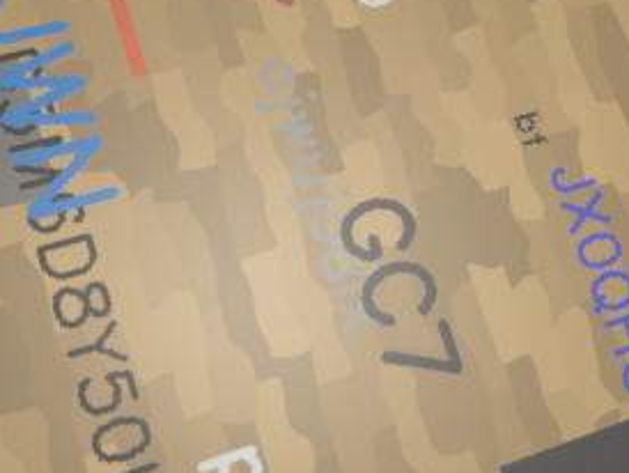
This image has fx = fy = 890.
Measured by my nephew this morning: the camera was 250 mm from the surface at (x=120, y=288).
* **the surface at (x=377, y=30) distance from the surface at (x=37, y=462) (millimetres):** 165
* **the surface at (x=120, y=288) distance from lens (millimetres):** 250
